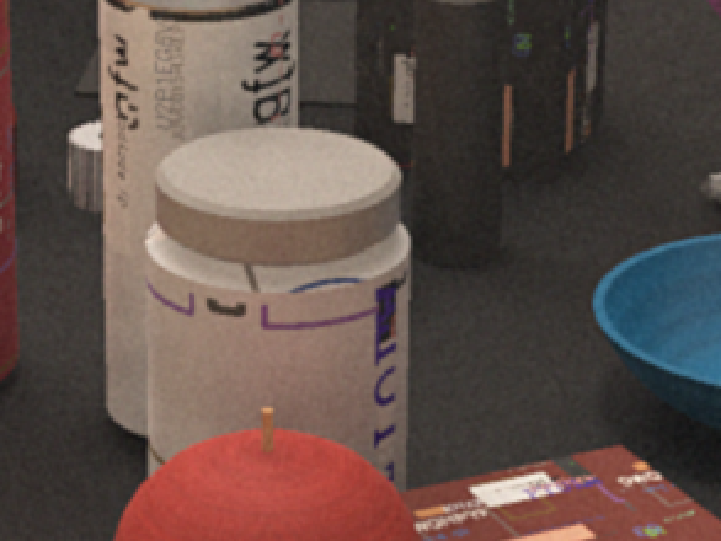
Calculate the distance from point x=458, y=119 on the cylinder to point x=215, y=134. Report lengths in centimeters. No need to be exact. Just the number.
16
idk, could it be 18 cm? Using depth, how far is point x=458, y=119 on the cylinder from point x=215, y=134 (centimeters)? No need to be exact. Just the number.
16
